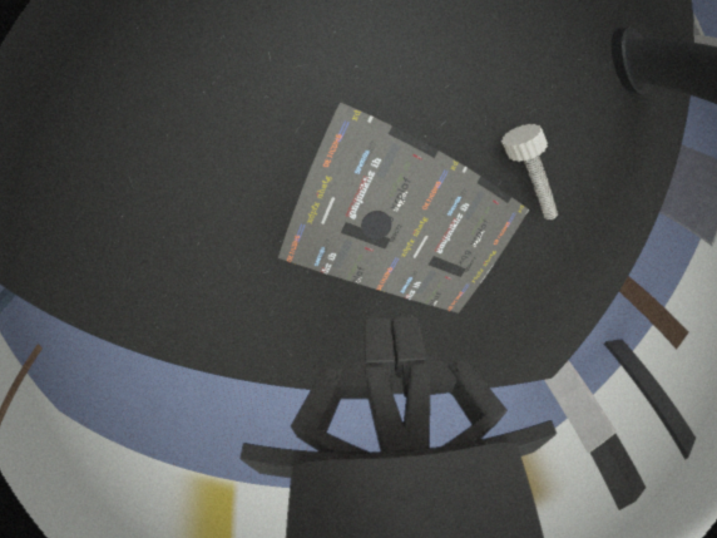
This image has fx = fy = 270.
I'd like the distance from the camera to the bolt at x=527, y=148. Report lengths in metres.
0.167 m.
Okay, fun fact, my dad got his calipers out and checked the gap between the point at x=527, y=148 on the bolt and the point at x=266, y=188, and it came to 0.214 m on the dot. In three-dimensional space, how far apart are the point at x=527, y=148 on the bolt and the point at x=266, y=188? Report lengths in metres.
0.214 m.
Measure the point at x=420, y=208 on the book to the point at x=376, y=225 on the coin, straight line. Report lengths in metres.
0.036 m.
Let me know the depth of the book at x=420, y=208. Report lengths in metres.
0.199 m.
